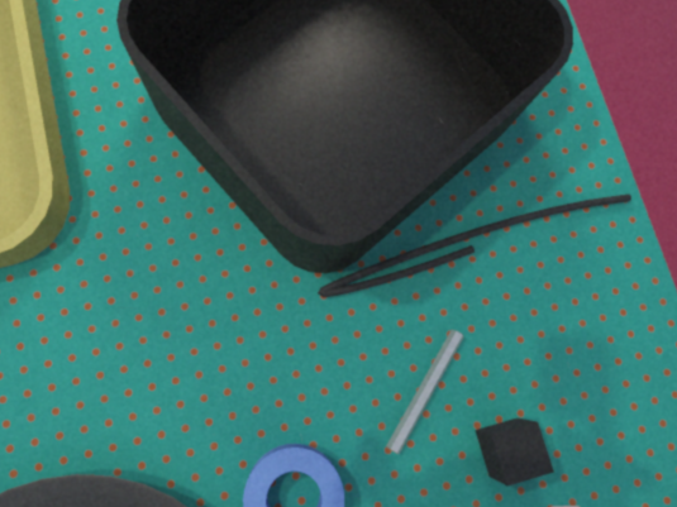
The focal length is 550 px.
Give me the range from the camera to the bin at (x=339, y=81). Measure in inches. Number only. 15.1
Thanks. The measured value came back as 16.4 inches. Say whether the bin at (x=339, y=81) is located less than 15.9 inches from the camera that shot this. No
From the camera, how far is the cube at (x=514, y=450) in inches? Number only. 13.5
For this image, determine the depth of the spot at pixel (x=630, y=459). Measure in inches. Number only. 14.9
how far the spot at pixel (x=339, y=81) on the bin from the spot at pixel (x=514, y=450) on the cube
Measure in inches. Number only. 11.2
